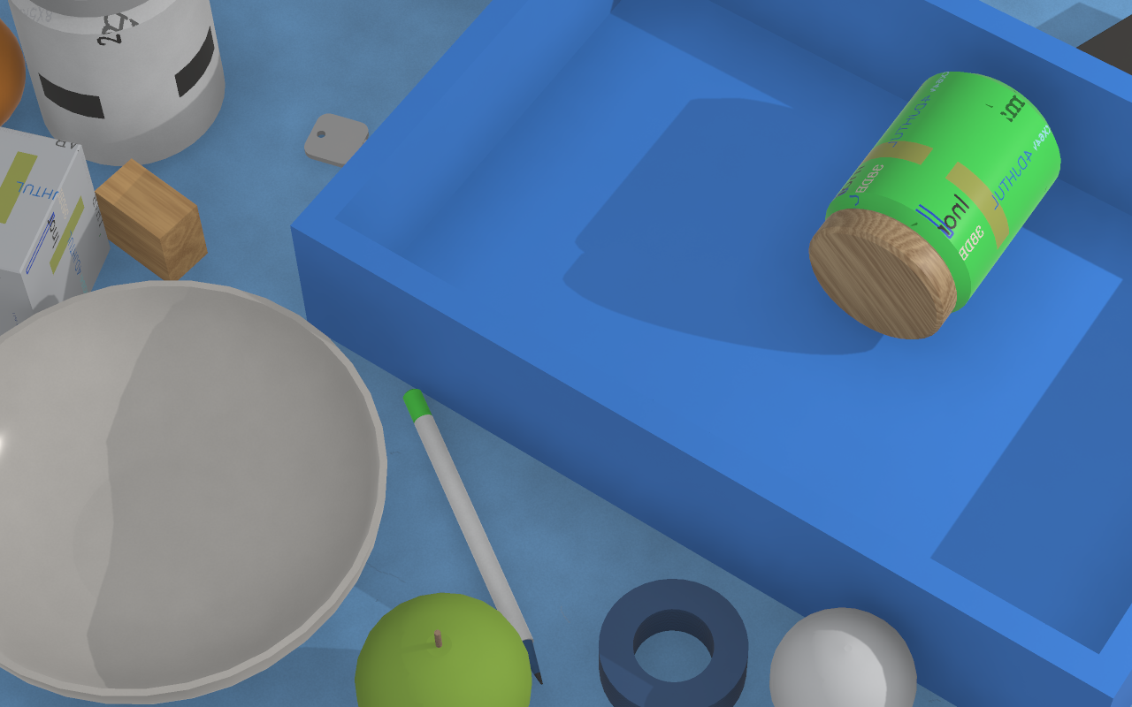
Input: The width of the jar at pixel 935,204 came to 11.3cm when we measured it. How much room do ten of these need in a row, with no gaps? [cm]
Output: 113cm.
